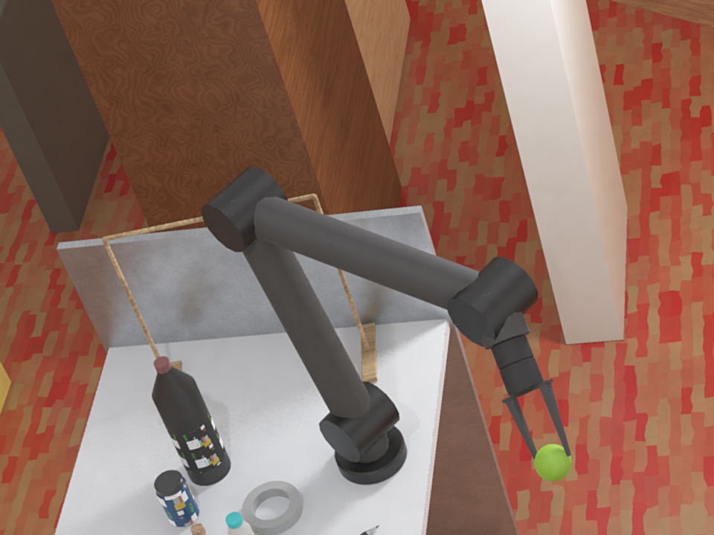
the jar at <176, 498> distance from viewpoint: 3.59 m
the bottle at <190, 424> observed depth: 3.6 m
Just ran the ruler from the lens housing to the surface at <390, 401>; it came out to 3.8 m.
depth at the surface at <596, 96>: 5.03 m
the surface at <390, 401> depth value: 3.8 m
